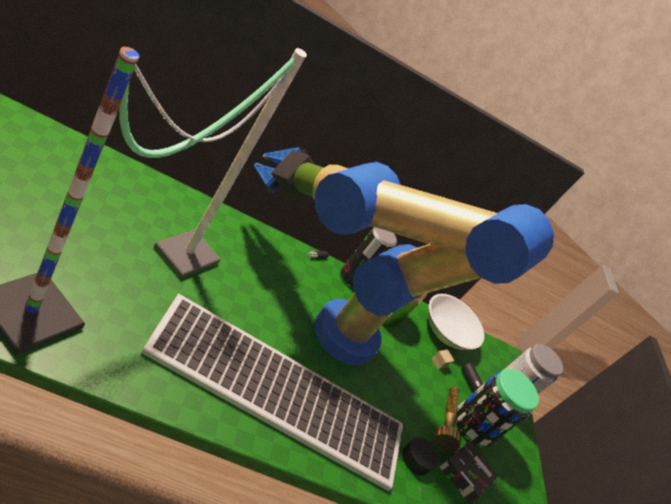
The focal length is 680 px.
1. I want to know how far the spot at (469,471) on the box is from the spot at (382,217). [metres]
0.458 m
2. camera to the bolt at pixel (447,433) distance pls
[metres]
1.145 m
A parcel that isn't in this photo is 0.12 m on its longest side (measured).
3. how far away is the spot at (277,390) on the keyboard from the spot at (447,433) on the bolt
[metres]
0.306 m
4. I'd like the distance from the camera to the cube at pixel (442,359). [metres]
1.305 m
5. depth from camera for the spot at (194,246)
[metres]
1.149 m
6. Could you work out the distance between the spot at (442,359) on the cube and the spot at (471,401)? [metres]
0.115 m
